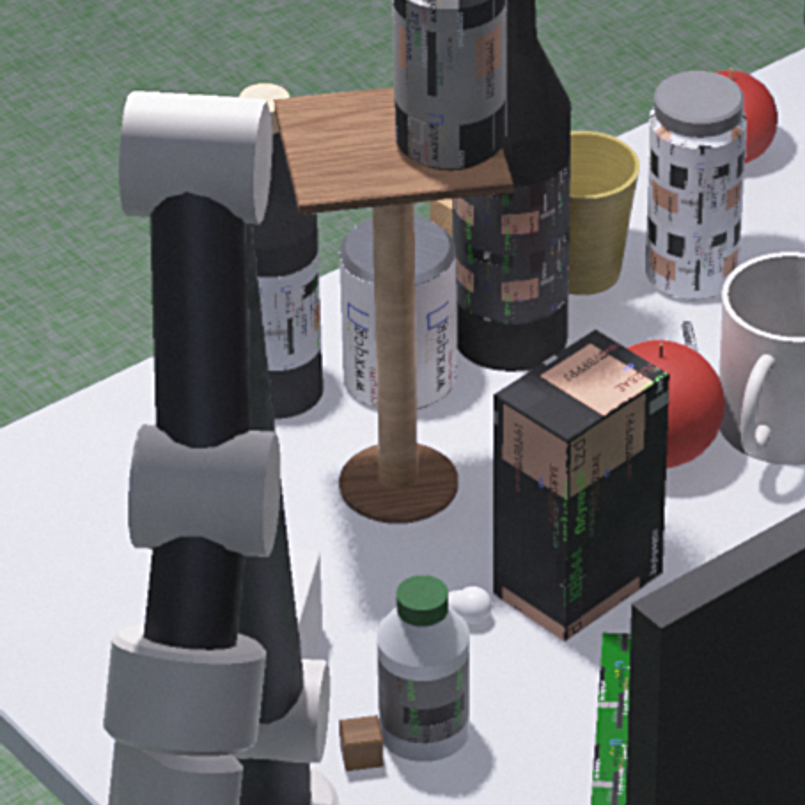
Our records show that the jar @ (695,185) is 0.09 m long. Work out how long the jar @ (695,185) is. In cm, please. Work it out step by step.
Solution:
True size = 9.0 cm, as given
So the length is 9.0 cm.
